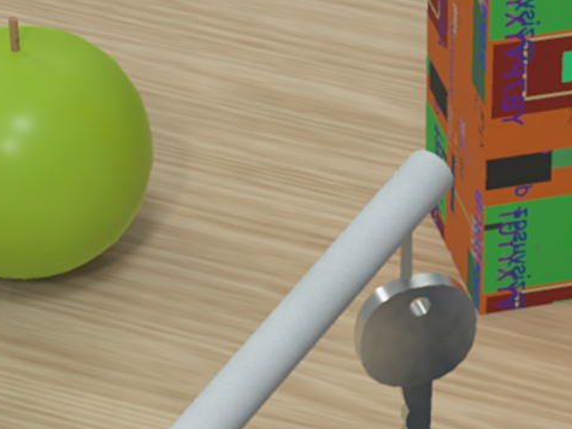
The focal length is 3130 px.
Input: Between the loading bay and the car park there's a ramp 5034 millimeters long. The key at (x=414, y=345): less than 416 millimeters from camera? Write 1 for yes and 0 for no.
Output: 0
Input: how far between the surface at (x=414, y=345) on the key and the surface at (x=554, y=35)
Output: About 281 millimeters.
